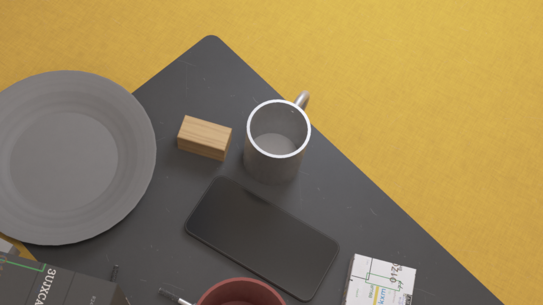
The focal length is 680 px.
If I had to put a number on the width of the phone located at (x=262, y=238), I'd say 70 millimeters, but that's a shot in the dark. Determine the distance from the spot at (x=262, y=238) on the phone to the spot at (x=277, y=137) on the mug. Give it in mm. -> around 123 millimeters
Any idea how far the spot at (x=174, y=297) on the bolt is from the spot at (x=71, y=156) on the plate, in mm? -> around 198 millimeters
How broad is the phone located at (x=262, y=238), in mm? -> around 77 millimeters
